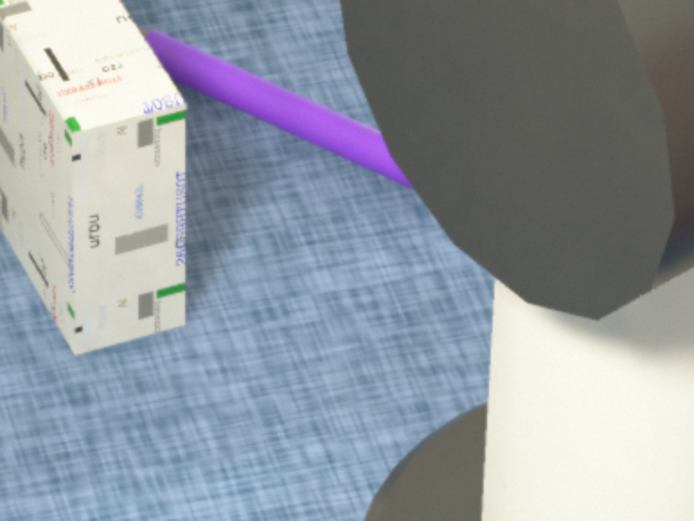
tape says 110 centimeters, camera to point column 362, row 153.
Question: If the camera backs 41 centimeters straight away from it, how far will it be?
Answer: 151 centimeters

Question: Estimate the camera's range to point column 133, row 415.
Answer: 104.8 centimeters

